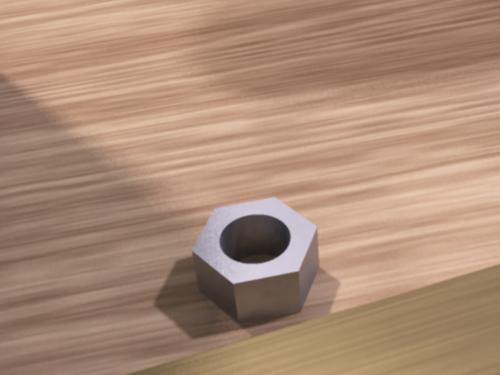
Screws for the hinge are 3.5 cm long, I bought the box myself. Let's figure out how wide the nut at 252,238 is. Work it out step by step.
Distance ≈ 24.0 cm
Opposite edges: (195, 271), (318, 248)
Size in the image = √((318 − 195)² + (271 − 248)²) = 125 px
Focal length ≈ 1030 px
True size = distance × size in the image / focal length = 24.0 × 125 / 1030 = 2.9 cm
